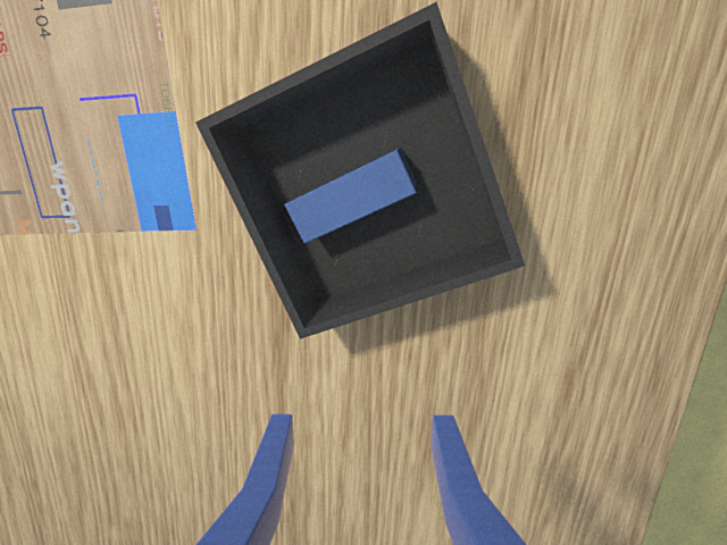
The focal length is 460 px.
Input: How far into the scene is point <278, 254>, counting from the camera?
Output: About 0.326 meters.
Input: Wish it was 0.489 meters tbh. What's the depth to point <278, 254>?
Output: Roughly 0.326 meters from the viewpoint.
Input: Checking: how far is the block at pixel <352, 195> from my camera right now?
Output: It's 0.315 meters away.
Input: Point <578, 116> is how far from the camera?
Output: 0.308 meters.
